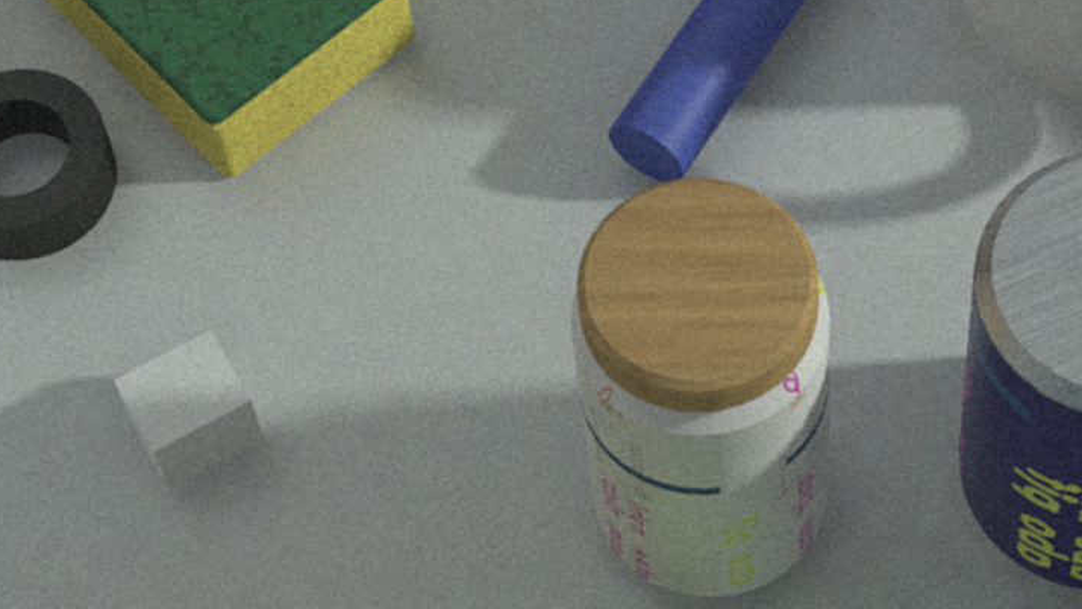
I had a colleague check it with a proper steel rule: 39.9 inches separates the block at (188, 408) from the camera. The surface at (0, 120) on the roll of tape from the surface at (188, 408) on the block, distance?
5.4 inches.
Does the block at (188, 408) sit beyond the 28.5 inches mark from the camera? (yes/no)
Yes.
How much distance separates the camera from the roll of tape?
43 inches.
